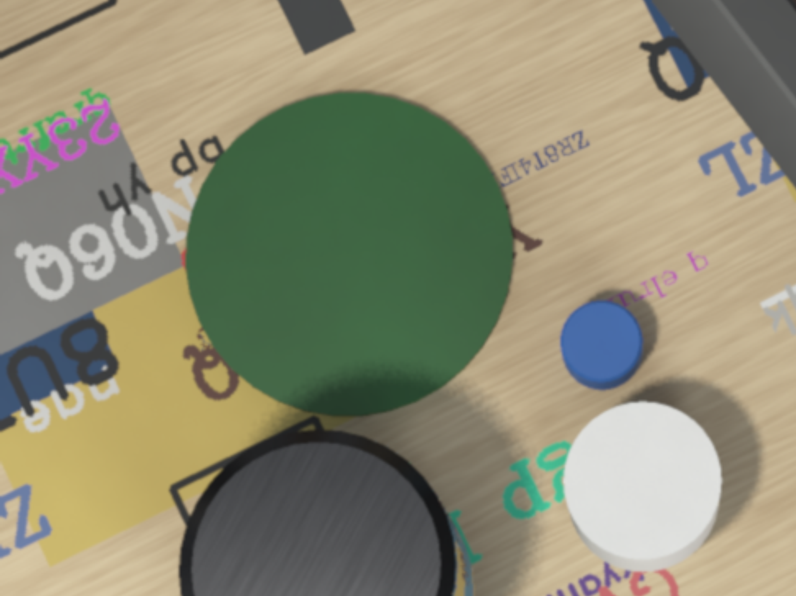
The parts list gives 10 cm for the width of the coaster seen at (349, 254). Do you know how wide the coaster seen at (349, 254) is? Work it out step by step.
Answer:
True size = 10.0 cm (your figure)
No estimate is needed, so the answer is 10.0 cm.
